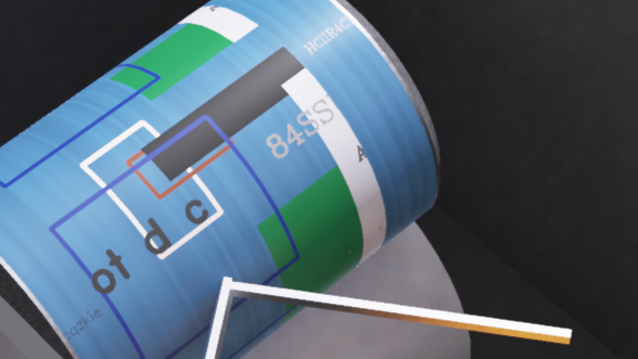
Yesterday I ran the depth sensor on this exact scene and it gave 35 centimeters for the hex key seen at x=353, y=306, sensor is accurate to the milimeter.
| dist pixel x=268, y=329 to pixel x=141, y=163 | 4.1 centimeters |
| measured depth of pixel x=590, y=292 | 46.3 centimeters |
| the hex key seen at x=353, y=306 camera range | 35 centimeters |
